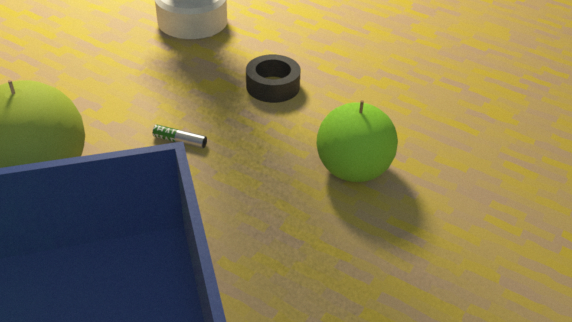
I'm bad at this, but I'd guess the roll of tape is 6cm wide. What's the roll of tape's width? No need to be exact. About 5cm
